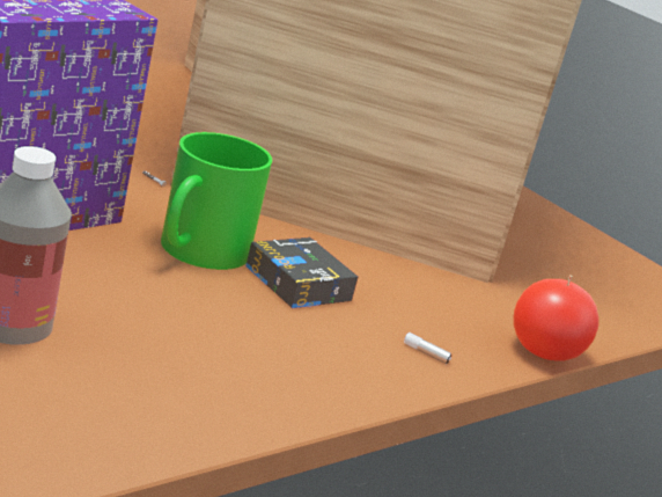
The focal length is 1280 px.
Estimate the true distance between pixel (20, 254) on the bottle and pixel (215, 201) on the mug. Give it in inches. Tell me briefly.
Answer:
I get 9.6 inches.
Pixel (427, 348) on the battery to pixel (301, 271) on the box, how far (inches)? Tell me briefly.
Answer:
It's about 5.4 inches.
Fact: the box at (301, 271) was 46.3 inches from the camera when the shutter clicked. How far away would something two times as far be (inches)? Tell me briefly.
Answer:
Going by the figure you gave, it's 92.6 inches.
